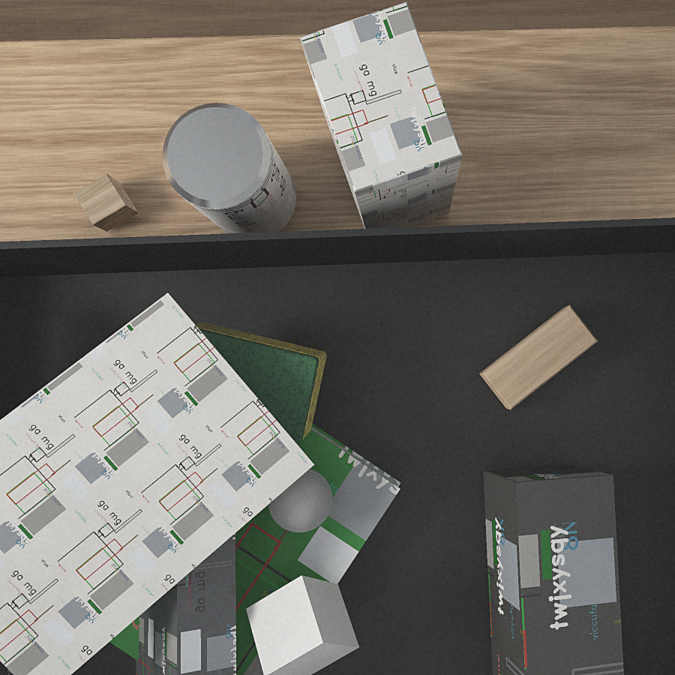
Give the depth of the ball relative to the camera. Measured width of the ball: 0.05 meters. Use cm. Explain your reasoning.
True size: about 5.0 cm (your figure)
Opposite edges: (280, 526), (328, 484)
Size in the image = sqrt((328 - 280)^2 + (526 - 484)^2) = 64 px
Focal length: about 820 px
Distance = focal length * true size / size in the image = 820 * 5.0 / 64 = 64.1 cm
